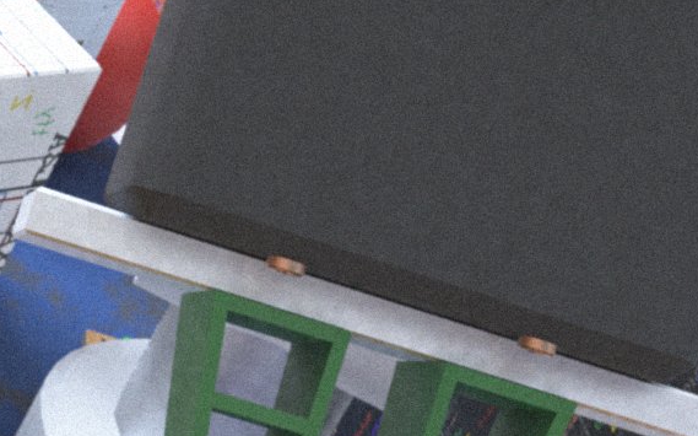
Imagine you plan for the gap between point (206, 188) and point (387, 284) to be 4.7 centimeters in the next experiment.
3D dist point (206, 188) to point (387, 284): 2.6 centimeters
